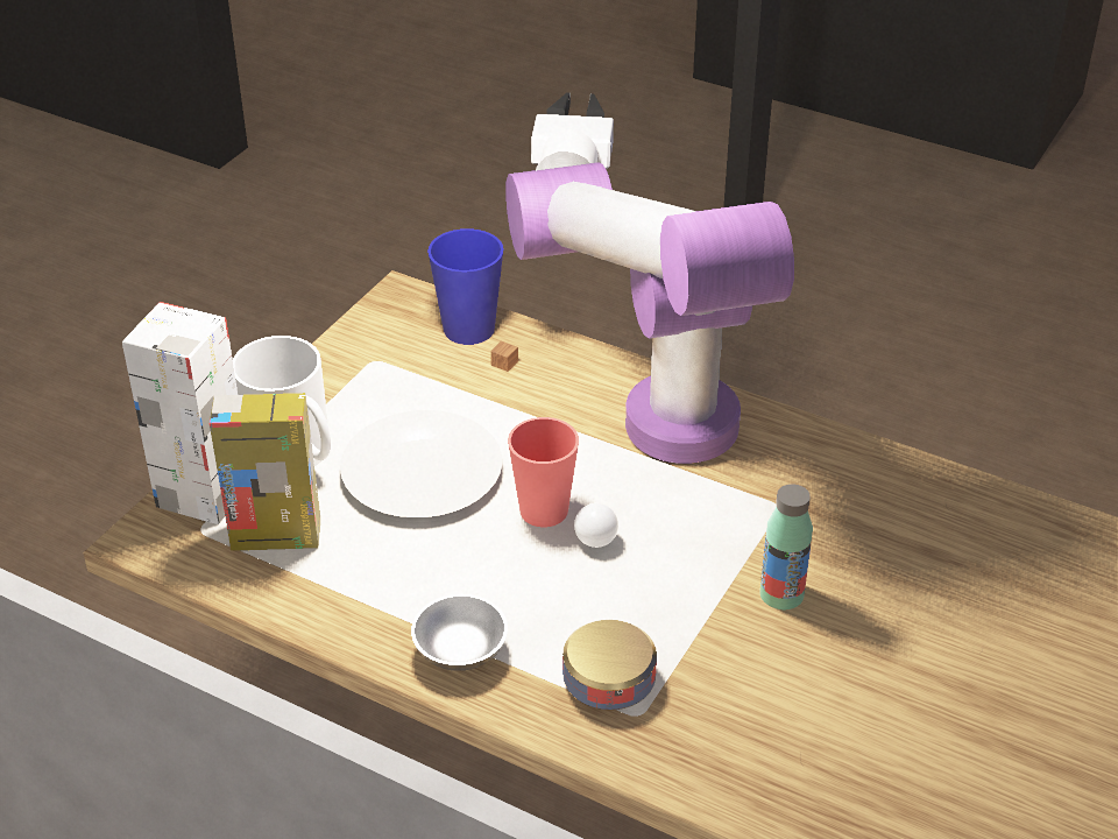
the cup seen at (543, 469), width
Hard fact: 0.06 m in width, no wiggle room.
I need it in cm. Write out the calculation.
True size ≈ 6.0 cm, as given
No estimate is needed, so the answer is 6.0 cm.
